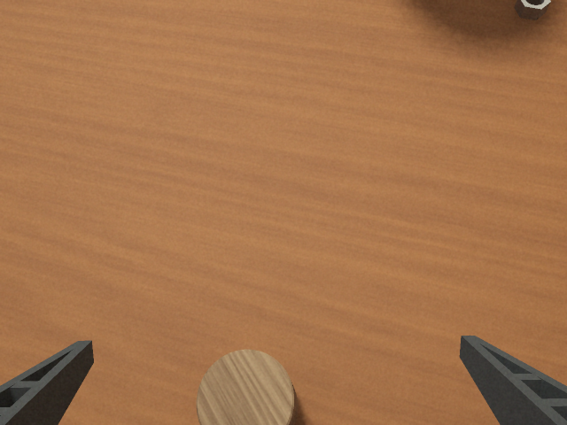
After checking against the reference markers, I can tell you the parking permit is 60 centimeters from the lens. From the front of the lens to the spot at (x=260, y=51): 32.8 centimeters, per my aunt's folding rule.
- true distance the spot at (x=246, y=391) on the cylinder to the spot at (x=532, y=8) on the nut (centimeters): 29.7
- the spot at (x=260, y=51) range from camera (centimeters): 32.8
